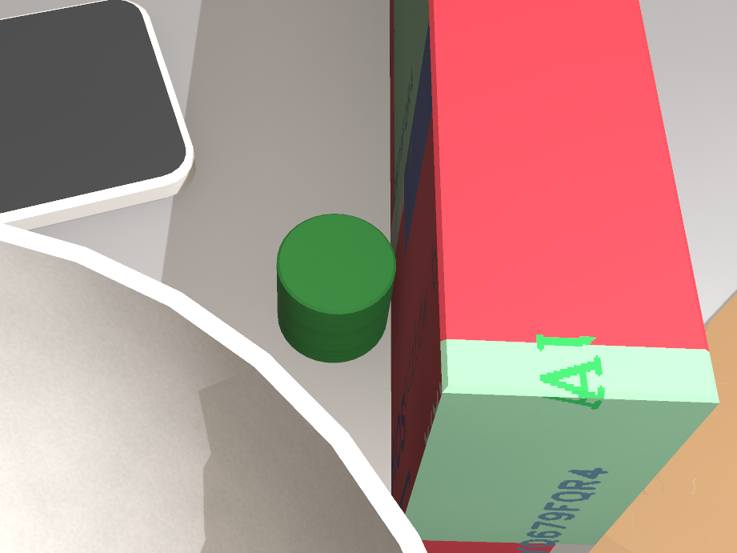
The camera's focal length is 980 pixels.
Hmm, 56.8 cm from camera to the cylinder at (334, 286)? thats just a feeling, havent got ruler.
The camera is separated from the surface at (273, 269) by 24.9 cm.
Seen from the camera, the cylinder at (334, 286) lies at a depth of 21.9 cm.
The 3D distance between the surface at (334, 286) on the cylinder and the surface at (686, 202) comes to 11 cm.
